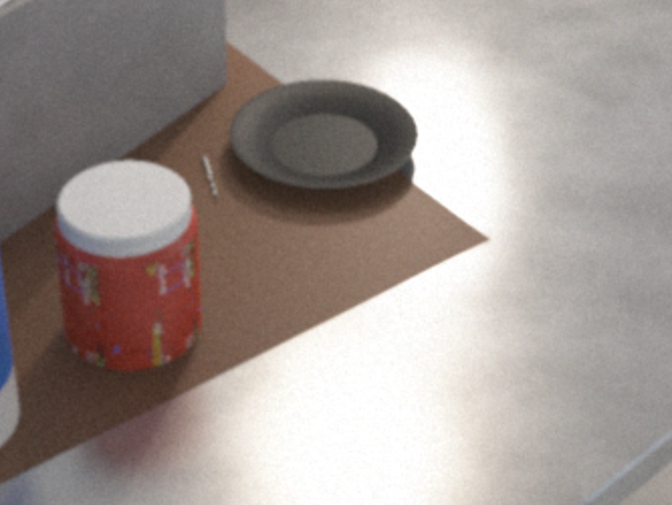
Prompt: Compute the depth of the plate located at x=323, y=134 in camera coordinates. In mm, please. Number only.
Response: 1238

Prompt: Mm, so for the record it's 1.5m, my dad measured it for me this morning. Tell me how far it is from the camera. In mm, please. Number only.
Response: 1500

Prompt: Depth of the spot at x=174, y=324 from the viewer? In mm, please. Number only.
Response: 1241

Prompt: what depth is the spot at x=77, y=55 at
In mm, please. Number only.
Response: 1367

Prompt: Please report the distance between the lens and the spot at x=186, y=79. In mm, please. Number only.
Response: 1515

